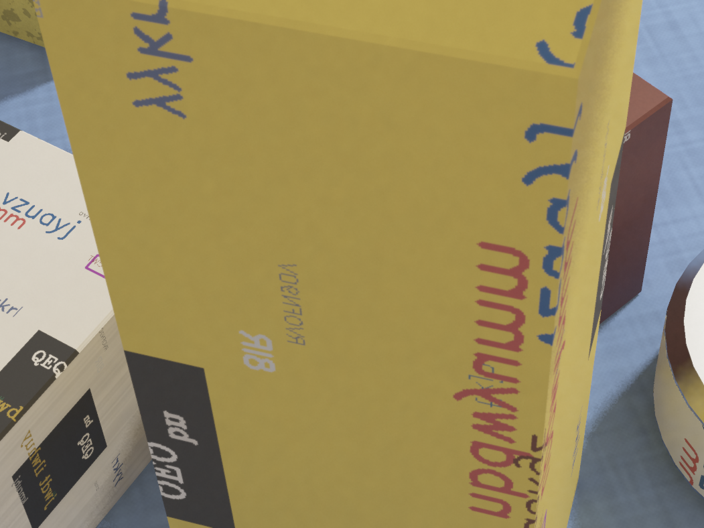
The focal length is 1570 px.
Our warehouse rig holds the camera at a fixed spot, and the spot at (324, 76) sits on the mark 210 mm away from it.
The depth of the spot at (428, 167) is 218 mm.
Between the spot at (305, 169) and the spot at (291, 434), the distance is 73 mm.
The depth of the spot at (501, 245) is 226 mm.
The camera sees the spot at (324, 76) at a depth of 210 mm.
